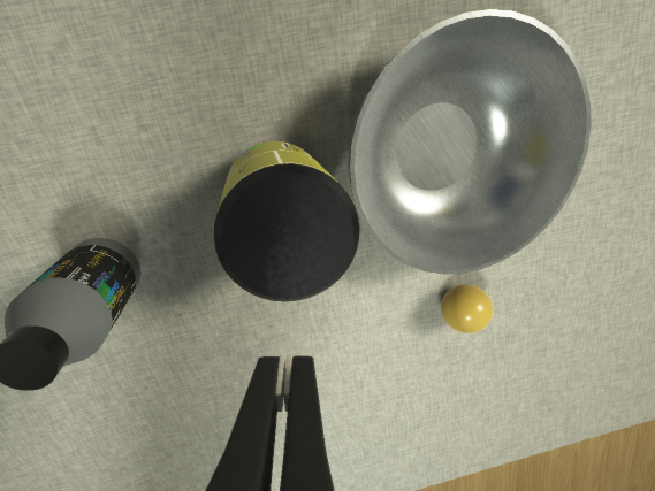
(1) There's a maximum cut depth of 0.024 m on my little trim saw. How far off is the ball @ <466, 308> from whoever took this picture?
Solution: 0.318 m
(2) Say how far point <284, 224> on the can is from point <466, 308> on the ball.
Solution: 0.199 m
